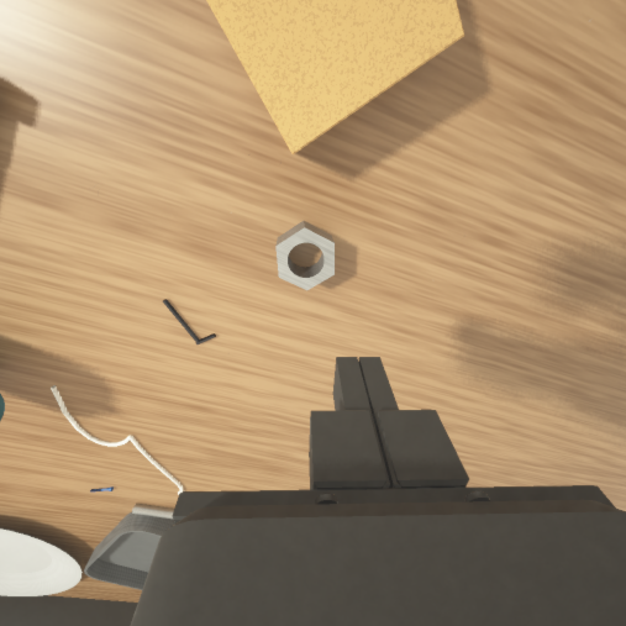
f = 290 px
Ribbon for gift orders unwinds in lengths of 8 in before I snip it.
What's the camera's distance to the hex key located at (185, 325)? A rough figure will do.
9 in
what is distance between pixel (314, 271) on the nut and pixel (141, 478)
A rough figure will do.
13 in
